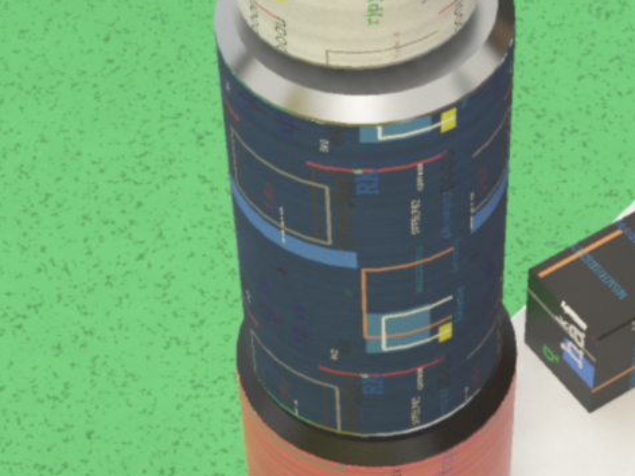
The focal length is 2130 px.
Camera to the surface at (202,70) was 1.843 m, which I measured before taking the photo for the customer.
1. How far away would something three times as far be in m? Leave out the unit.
5.529
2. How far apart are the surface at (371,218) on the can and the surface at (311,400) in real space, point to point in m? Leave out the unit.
0.075
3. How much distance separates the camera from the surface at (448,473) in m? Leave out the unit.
0.547
